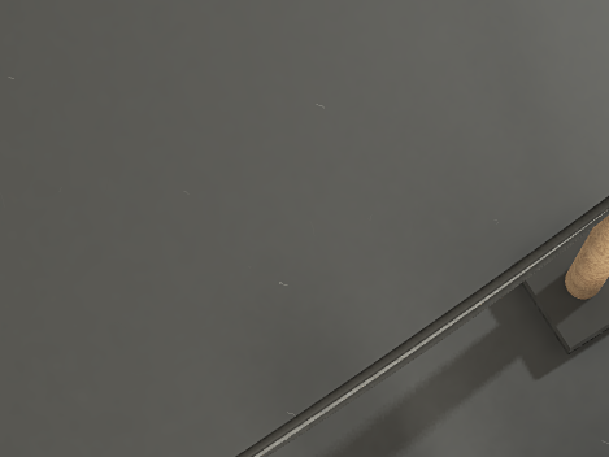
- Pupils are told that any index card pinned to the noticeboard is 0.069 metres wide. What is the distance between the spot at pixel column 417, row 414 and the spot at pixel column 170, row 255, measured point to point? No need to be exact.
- About 0.2 metres apart.
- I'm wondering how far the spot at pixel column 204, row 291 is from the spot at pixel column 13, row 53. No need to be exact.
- I'd say 0.2 metres.
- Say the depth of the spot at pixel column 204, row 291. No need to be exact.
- Approximately 1.8 metres.
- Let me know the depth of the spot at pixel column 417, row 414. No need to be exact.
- About 1.8 metres from the camera.
